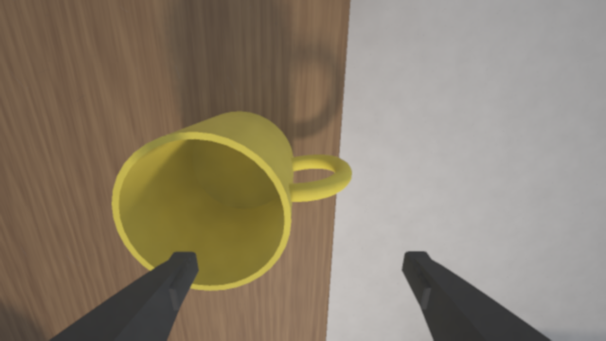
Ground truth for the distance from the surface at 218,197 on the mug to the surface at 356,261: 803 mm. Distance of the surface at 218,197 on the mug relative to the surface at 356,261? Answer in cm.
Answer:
80.3
